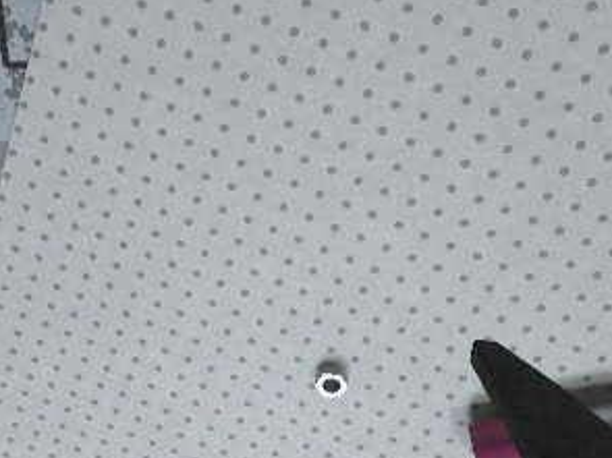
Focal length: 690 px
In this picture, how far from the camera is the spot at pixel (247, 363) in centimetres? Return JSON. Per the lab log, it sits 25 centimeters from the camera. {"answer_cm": 25}
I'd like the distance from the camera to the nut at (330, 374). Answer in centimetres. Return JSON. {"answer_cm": 24.4}
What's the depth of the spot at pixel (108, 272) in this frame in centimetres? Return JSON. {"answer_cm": 23.5}
